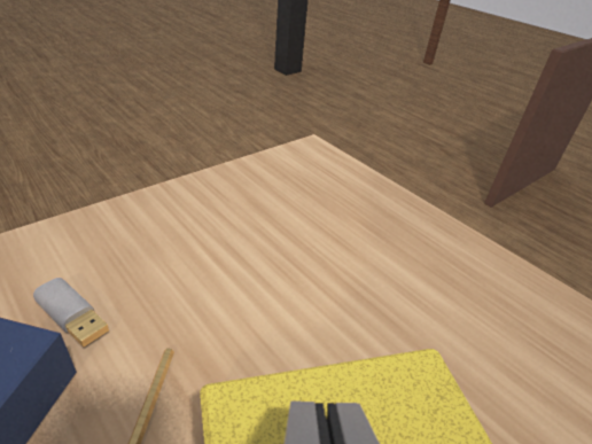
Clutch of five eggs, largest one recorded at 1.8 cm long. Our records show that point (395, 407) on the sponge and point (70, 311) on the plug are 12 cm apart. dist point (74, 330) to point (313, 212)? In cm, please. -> 13.1
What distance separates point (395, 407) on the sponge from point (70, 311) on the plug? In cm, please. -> 12
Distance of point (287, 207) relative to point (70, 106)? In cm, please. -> 190.8
